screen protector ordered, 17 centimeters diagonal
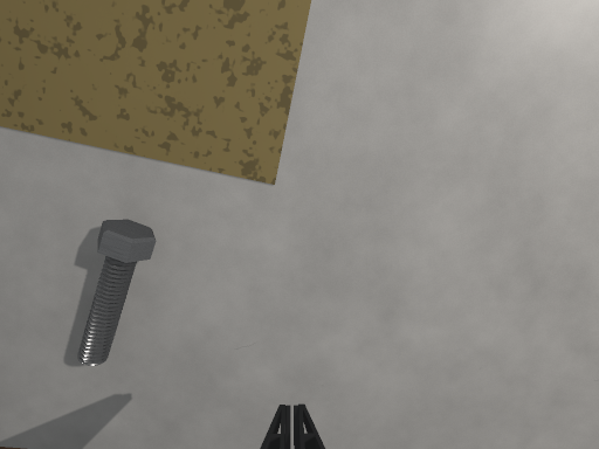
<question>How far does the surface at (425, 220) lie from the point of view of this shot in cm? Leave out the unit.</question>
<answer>24.5</answer>
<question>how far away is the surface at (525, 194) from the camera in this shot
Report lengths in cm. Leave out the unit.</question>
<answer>24.1</answer>
